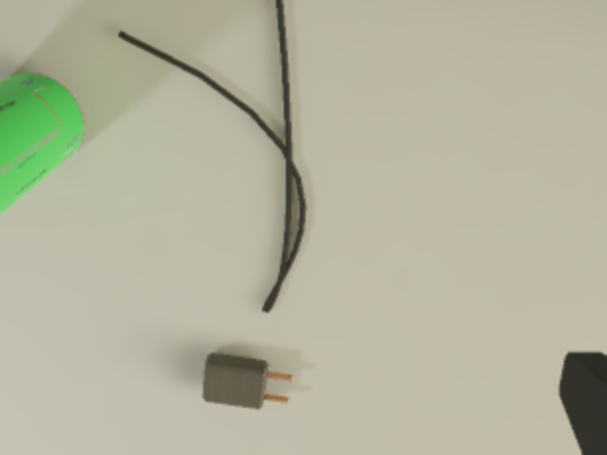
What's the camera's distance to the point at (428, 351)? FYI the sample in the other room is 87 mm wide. Around 439 mm.
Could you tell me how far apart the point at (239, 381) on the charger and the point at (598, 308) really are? Just about 235 mm.
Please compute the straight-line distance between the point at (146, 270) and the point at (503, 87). Estimated: 241 mm.
